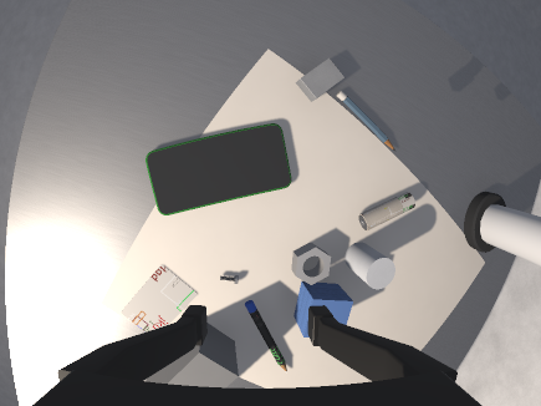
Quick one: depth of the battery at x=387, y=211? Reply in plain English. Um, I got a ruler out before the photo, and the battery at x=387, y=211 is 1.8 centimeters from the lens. It looks closer to 32.1 centimeters, so I'd double-check that 1.8 centimeters.
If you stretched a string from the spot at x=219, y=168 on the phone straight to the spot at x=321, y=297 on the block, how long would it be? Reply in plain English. Roughly 17 centimeters.
